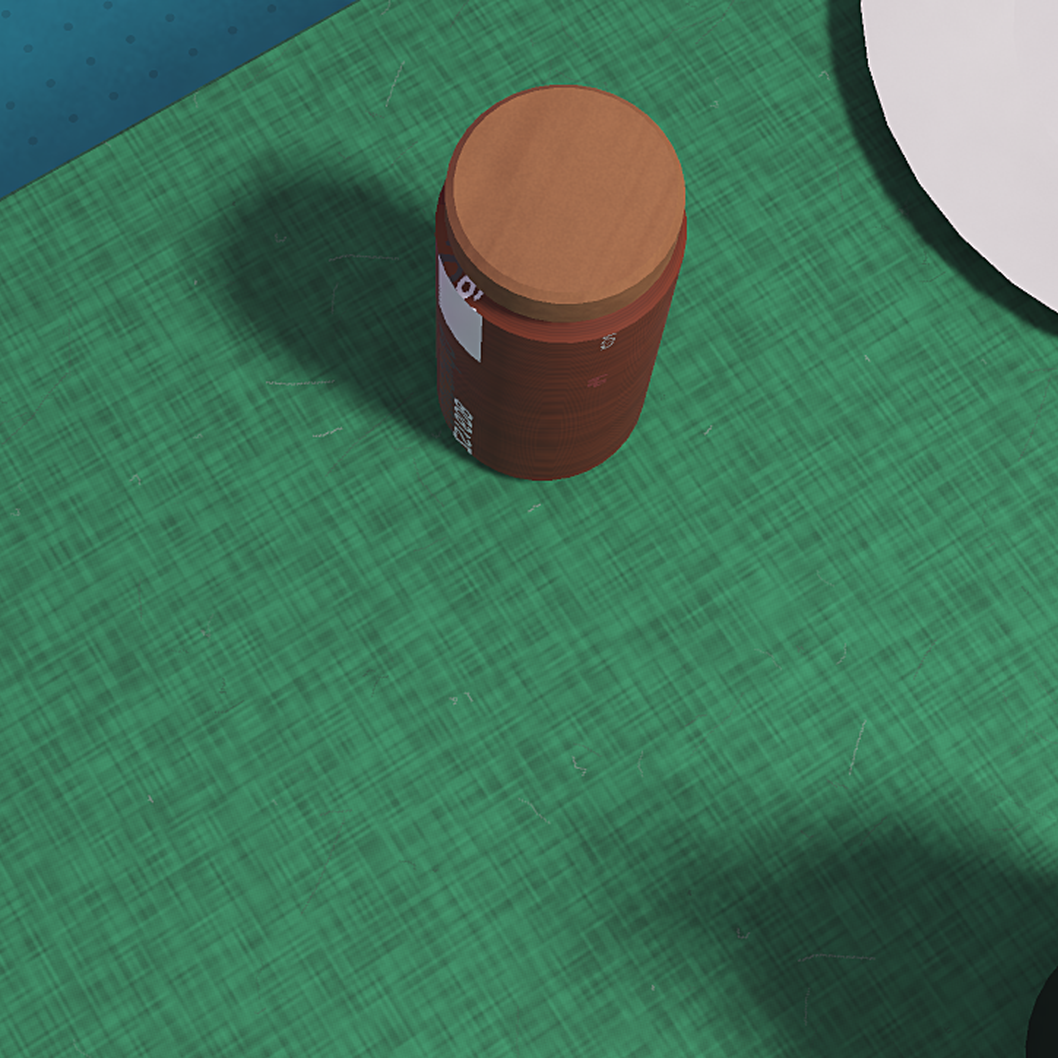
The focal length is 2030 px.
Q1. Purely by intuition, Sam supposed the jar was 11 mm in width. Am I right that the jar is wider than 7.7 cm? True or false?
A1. False.

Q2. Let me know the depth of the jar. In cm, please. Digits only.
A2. 46.5

